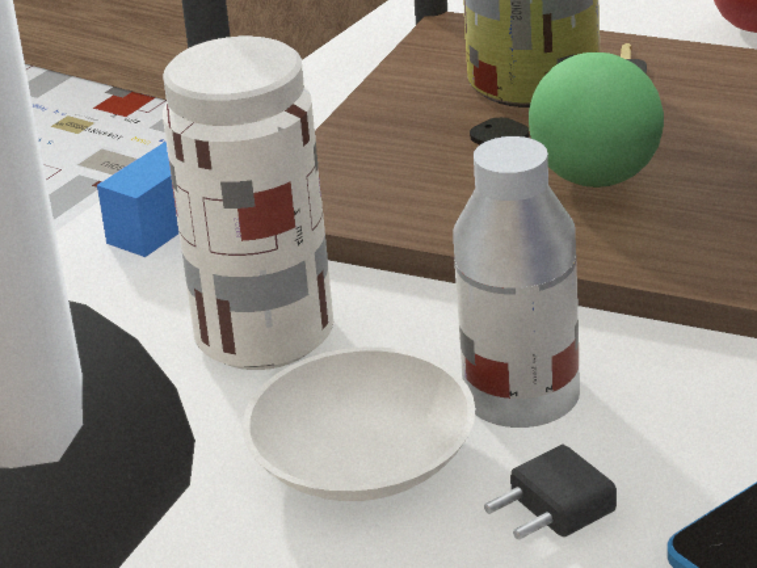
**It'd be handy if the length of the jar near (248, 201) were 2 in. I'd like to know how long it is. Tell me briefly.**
Somewhere around 5.8 in.

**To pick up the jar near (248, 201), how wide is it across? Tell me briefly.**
Somewhere near 2.4 in.

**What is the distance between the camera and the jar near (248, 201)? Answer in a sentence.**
I'd say 30.6 in.

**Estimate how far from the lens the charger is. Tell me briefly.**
About 28 in.

